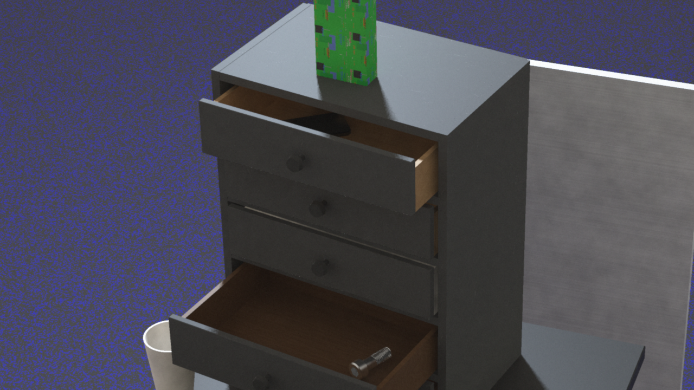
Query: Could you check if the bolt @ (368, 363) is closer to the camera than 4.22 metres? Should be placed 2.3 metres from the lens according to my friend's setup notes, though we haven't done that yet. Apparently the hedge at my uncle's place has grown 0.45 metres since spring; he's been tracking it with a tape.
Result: Yes.
